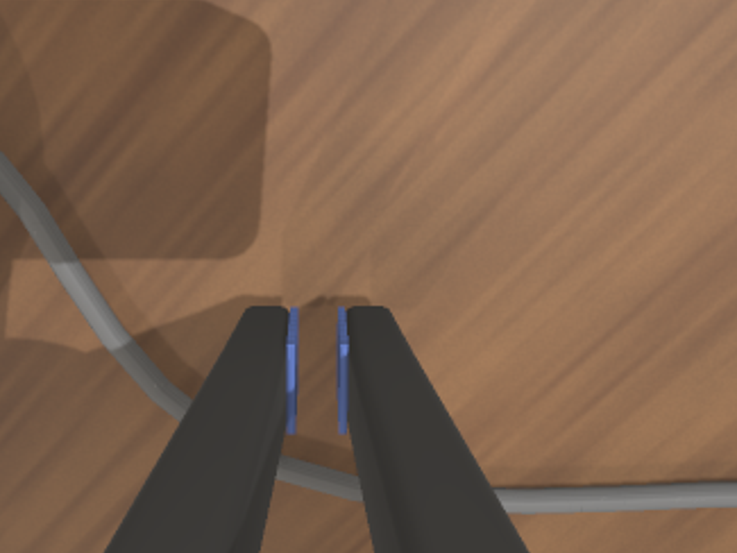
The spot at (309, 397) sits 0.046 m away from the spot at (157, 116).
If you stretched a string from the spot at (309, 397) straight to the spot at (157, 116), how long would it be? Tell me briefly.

0.046 m

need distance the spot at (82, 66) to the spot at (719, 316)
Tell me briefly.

0.094 m

